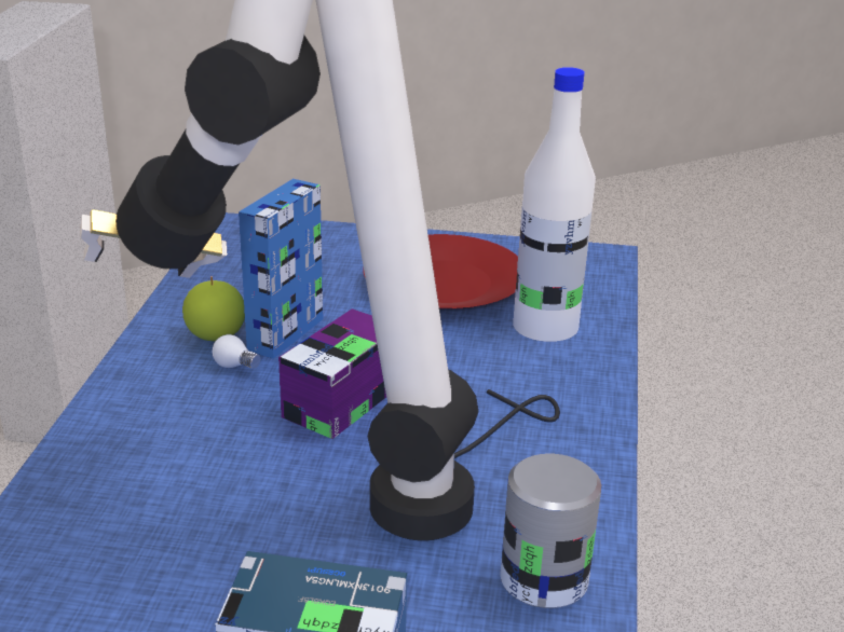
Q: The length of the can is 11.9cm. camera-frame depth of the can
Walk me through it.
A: Actual span = 11.9 cm (as stated)
Edges: (544, 607), (557, 454)
Apparent span = sqrt((557 - 544)^2 + (607 - 454)^2) = 154 px
Focal length ≈ 1170 px
Depth = focal length * actual span / apparent span = 1170 * 11.9 / 154 = 90.4 cm
